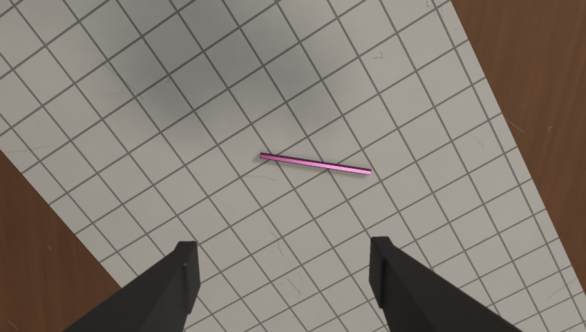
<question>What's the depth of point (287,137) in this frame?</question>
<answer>0.23 m</answer>
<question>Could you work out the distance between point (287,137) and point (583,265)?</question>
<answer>0.217 m</answer>
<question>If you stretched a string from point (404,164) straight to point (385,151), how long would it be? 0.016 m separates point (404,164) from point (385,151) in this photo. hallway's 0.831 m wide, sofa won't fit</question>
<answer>0.016 m</answer>
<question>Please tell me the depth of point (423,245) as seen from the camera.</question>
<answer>0.27 m</answer>
